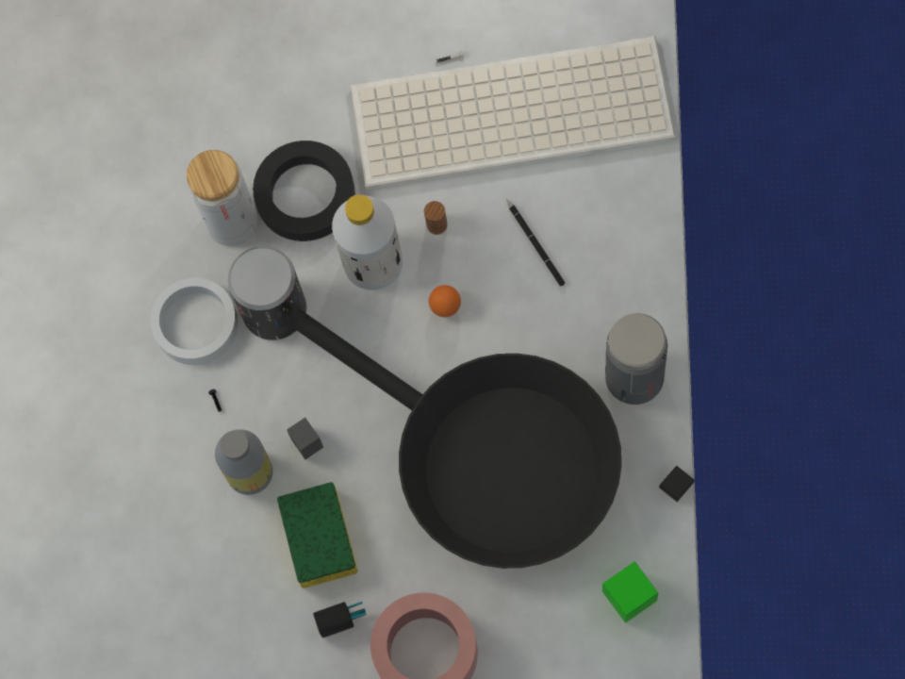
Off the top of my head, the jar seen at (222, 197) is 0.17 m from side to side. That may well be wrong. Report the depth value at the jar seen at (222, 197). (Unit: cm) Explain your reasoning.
Actual span ≈ 5.9 cm
Edges: (197, 208), (246, 186)
Span in pixels = √((246 − 197)² + (208 − 186)²) = 54 px
Focal length ≈ 2150 px
Depth = focal length × actual span / span in pixels = 2150 × 5.9 / 54 = 234.9 cm
